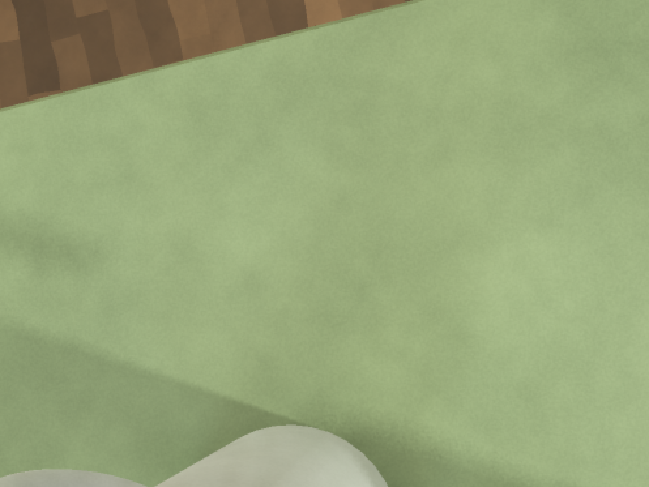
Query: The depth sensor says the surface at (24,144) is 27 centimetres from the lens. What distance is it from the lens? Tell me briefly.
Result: Using the given value, 27 centimetres.
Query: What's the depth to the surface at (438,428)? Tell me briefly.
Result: The depth is 23.6 centimetres.
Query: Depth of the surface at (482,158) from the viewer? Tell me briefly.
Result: The camera is 24.4 centimetres from the surface at (482,158).
